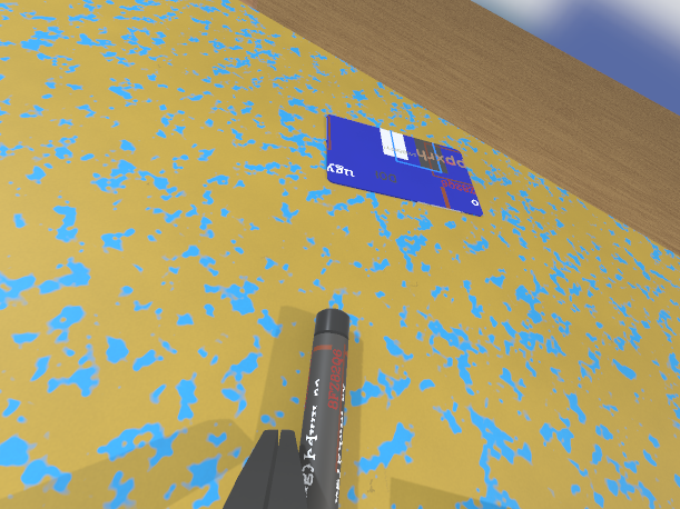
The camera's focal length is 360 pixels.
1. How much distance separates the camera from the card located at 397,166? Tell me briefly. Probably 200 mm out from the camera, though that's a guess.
Relative to the camera, the card located at 397,166 sits at a depth of 192 mm.
